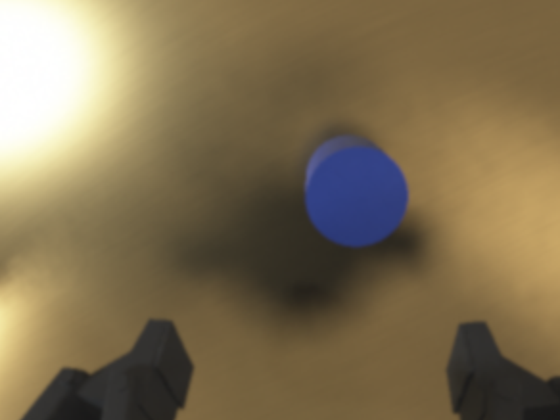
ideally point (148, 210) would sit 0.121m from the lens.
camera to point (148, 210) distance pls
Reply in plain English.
About 0.137m.
